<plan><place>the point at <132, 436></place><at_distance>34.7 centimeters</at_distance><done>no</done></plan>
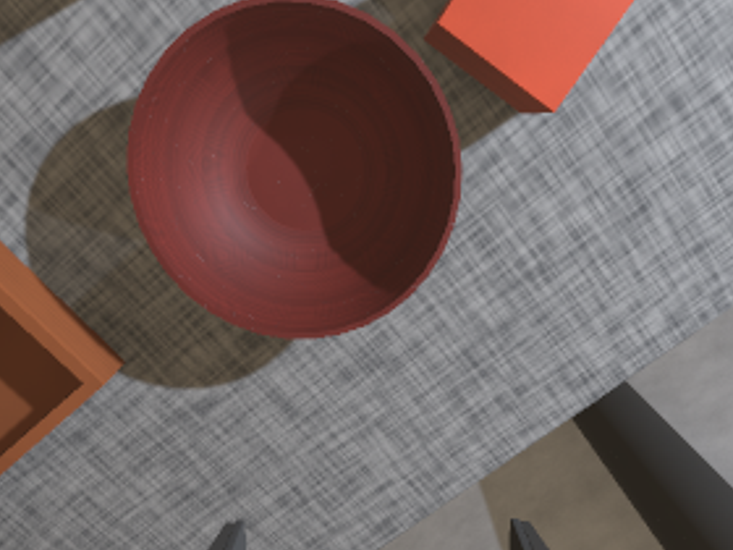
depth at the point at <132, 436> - 38.7 centimeters.
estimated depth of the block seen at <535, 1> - 28 centimeters.
